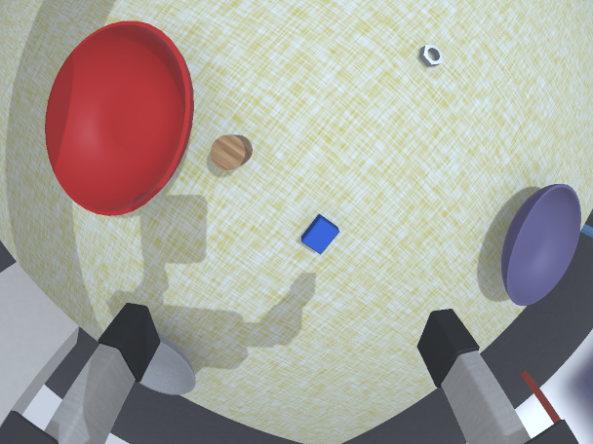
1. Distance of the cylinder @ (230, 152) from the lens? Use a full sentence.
Along the camera's viewing axis, the cylinder @ (230, 152) is 15.3 cm out.
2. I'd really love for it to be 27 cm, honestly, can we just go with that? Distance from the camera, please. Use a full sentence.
The z-distance from the camera to the cylinder @ (230, 152) is 15.3 cm.
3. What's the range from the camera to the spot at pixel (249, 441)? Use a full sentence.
The spot at pixel (249, 441) is at a depth of 190.9 cm.
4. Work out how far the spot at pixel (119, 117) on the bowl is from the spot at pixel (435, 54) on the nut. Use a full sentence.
Going straight from the spot at pixel (119, 117) on the bowl to the spot at pixel (435, 54) on the nut covers 25.4 cm.
